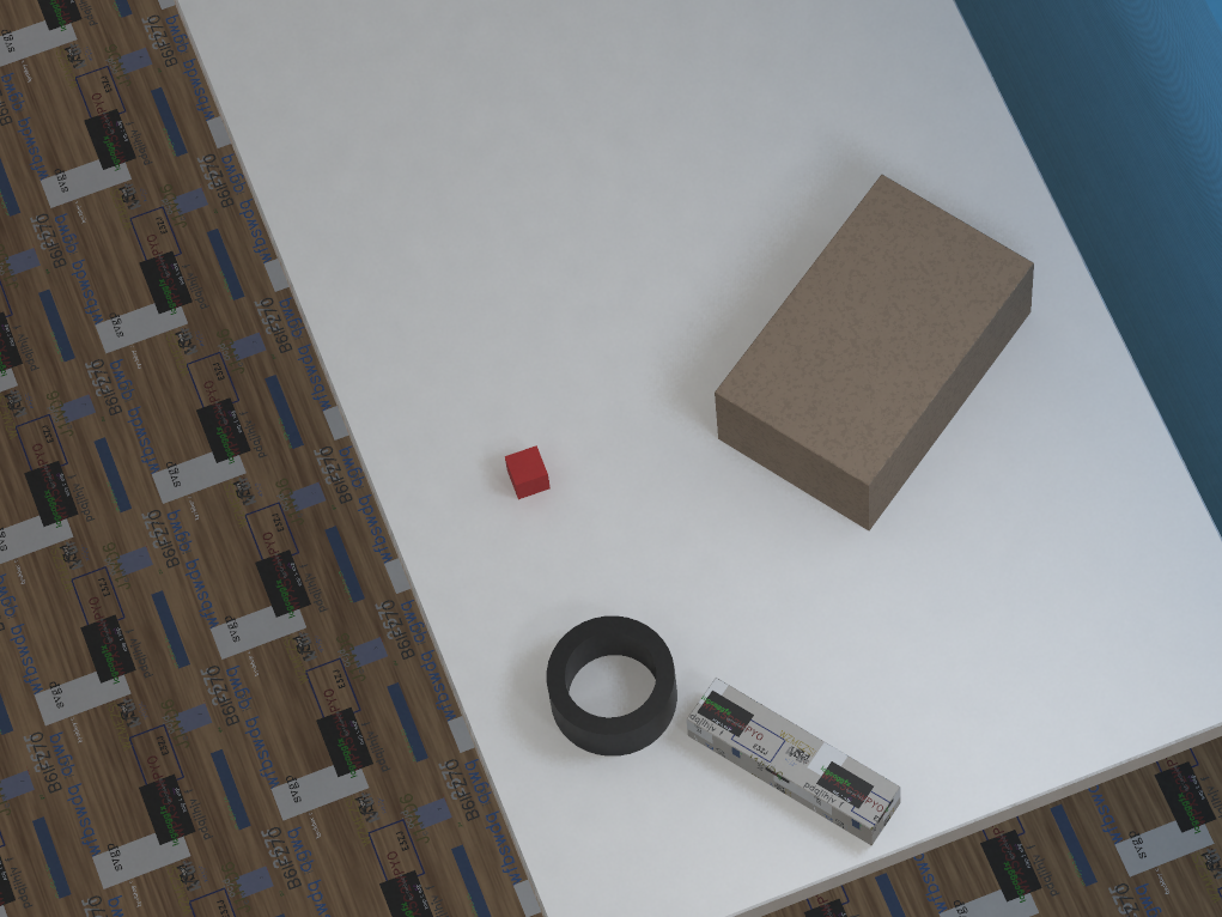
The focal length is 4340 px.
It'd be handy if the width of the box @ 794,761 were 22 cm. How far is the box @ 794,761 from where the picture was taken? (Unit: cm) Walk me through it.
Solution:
Real span ≈ 5.2 cm
Edge pixels: (777, 788), (809, 733)
Span in pixels = √((809 − 777)² + (788 − 733)²) = 64 px
Distance from the camera = focal length × real span ÷ span in pixels = 4340 × 5.2 ÷ 64 = 352.6 cm
